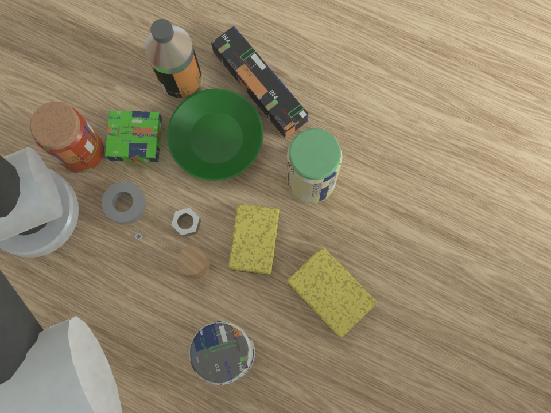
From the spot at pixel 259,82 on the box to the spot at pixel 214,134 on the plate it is 0.108 m.
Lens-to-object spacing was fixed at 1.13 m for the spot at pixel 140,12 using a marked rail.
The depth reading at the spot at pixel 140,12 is 1.13 m.
